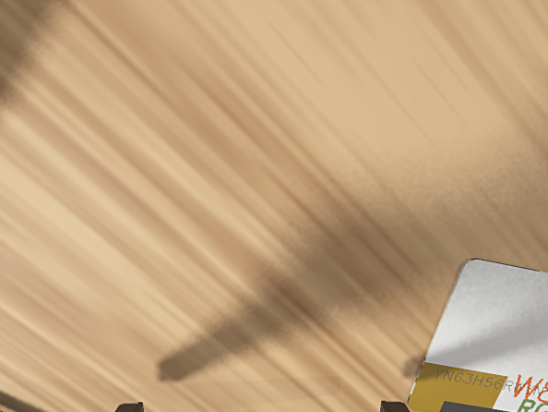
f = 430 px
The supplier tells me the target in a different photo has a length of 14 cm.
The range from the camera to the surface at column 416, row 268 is 12 cm.
